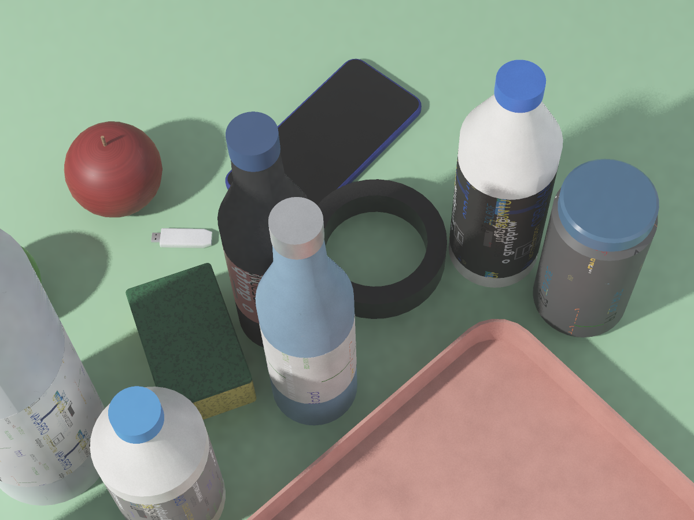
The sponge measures 63mm across.
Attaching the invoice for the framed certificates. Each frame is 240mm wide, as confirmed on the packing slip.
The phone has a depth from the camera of 983mm.
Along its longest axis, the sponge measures 103mm.
